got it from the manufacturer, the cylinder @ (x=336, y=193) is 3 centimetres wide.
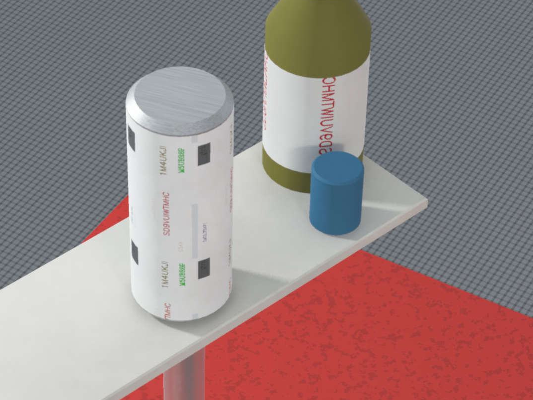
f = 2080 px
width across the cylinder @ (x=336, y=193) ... 3 centimetres
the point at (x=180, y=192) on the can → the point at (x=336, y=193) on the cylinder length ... 13 centimetres
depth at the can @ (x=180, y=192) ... 109 centimetres
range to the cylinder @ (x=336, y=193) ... 120 centimetres
